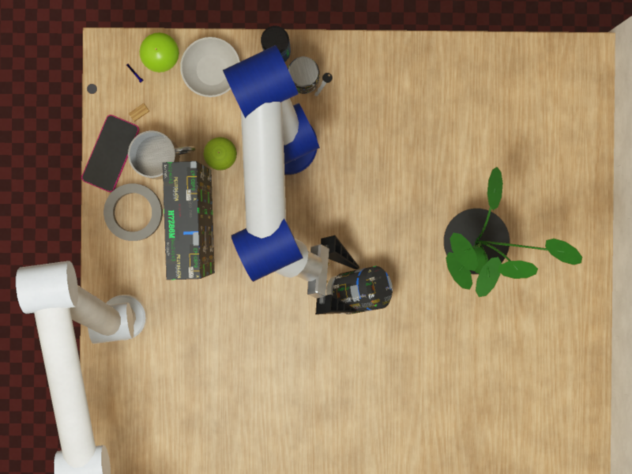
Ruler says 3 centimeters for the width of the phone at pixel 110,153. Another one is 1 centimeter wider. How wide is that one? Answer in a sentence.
That comes to 4 centimeters.
